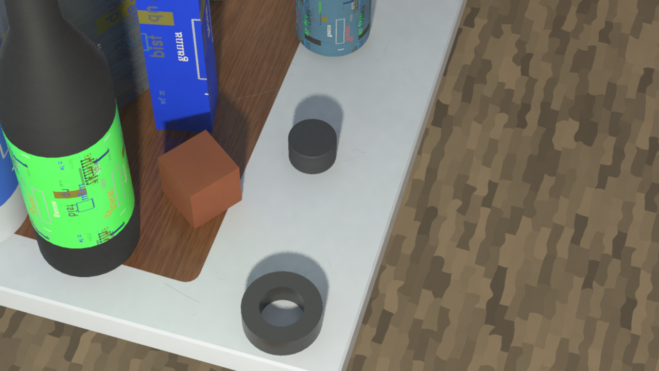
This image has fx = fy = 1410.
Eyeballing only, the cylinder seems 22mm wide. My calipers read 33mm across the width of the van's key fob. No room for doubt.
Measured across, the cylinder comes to 36mm.
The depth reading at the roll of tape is 983mm.
